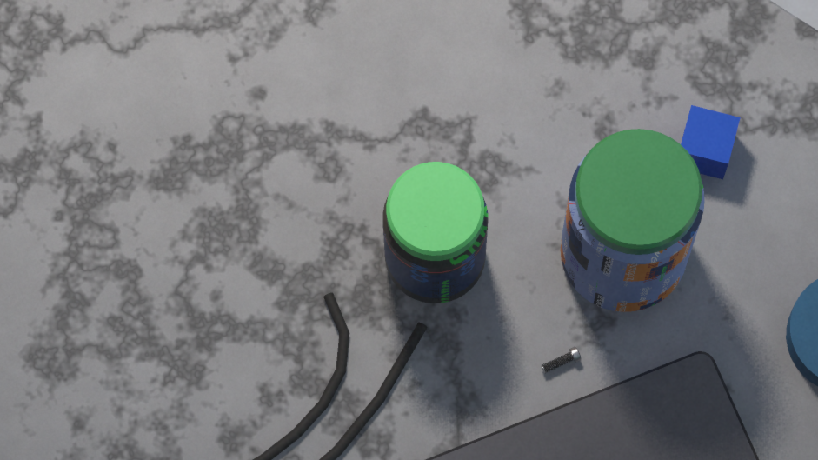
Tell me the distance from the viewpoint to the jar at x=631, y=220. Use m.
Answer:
about 1.51 meters
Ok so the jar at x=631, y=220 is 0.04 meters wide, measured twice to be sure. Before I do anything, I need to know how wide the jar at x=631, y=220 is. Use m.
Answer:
0.04 meters
